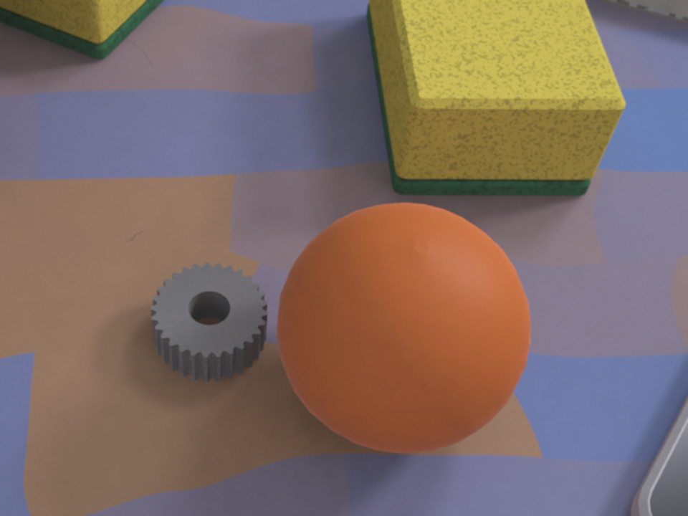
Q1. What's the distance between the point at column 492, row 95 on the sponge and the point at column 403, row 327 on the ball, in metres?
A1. around 0.094 meters

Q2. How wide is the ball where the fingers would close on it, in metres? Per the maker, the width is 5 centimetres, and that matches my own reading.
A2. 0.05 meters

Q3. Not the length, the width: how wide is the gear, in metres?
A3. around 0.027 meters

